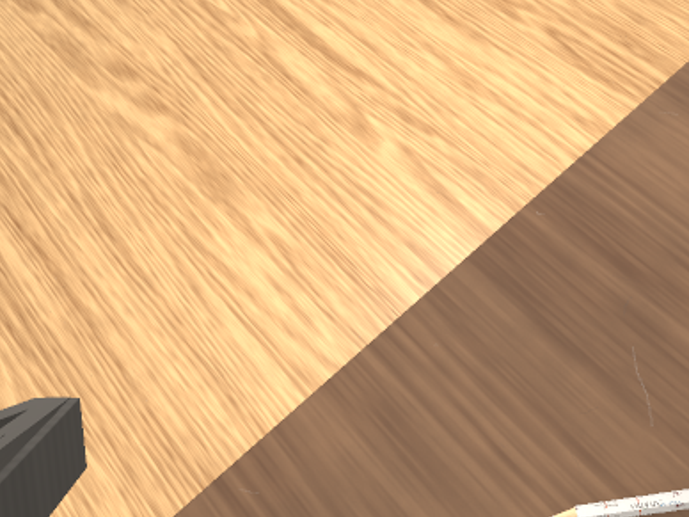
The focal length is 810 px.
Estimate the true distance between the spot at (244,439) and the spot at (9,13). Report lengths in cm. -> ~122.5 cm
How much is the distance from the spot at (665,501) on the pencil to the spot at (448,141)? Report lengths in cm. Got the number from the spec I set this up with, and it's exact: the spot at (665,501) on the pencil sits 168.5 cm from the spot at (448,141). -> 168.5 cm
